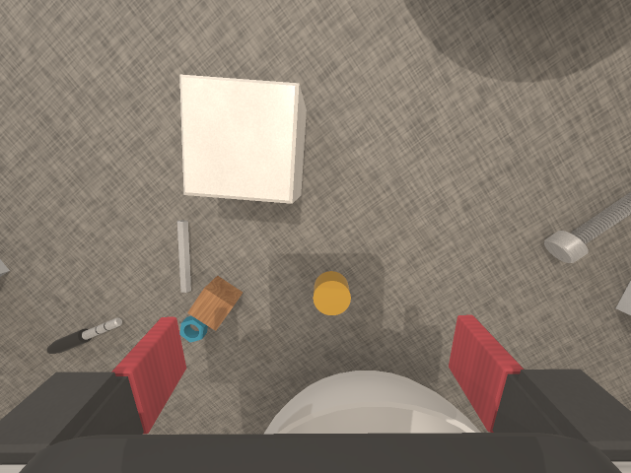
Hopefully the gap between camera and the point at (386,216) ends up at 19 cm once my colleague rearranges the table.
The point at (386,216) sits 17.4 cm from the camera.
